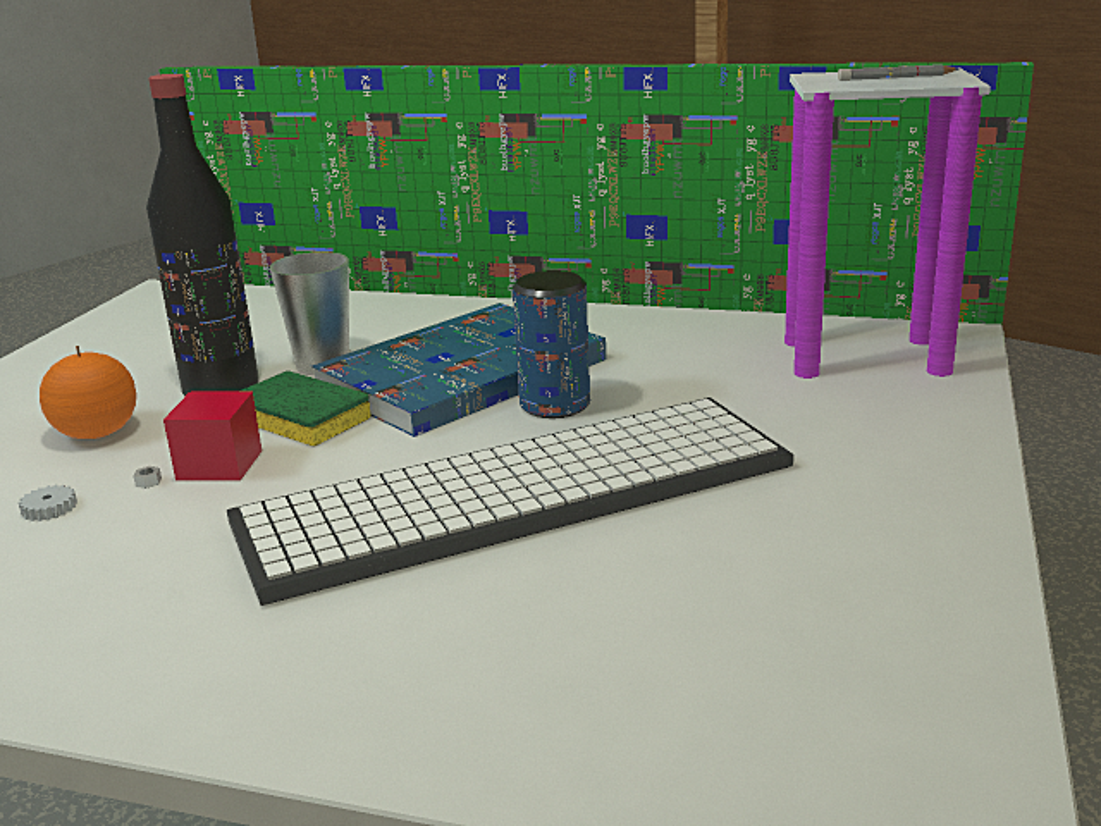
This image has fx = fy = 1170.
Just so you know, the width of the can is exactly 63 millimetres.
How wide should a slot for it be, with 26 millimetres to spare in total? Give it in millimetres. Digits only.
89
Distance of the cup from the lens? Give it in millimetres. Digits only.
1147
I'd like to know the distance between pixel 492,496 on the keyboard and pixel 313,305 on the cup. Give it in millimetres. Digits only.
354
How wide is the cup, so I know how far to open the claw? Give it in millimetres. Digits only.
64
